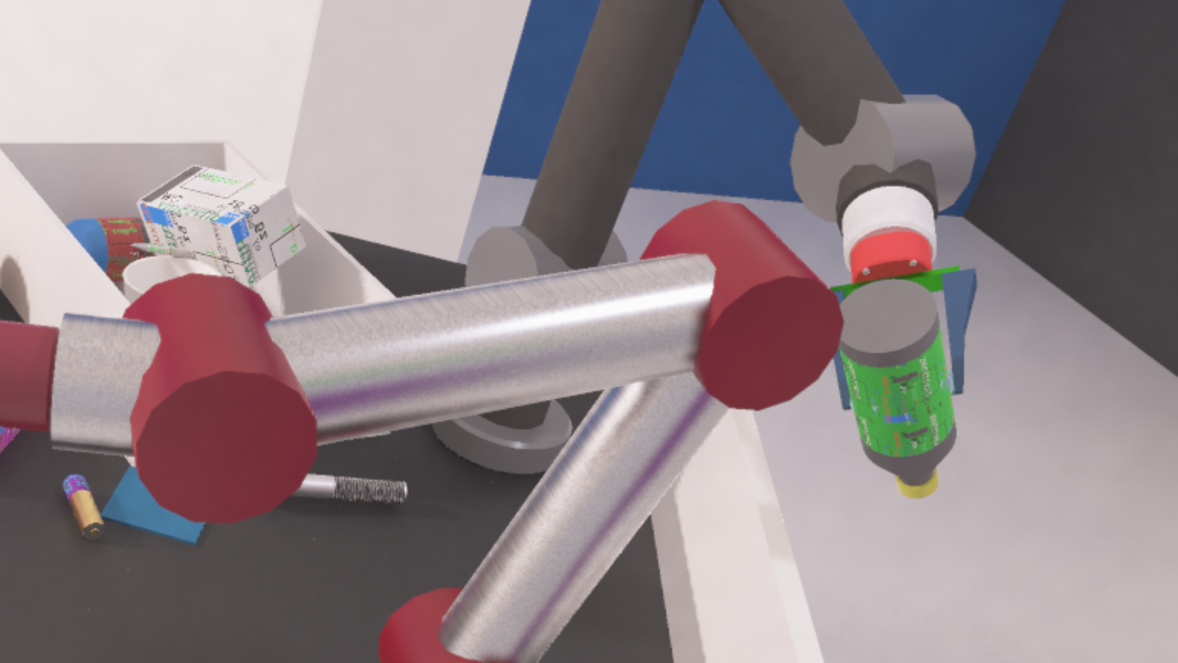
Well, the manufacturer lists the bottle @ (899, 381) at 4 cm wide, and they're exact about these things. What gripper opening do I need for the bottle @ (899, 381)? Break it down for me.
Real span = 4.0 cm (from the question)
Answer: 4.0 cm
